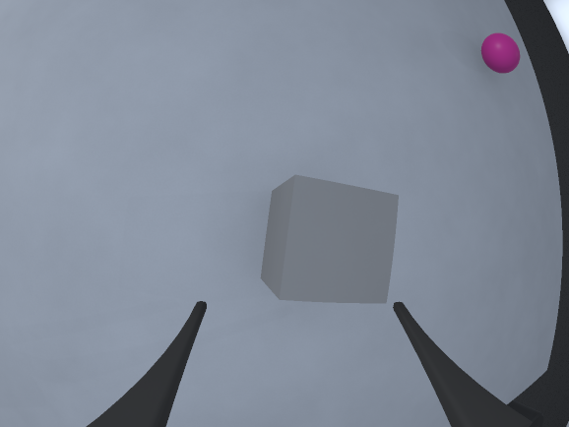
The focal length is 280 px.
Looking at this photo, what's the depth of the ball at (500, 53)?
168 millimeters
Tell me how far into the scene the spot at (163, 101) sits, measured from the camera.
133 millimeters
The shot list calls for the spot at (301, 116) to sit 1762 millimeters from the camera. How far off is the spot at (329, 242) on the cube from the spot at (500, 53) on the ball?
237 millimeters
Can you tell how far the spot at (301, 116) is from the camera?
150 millimeters
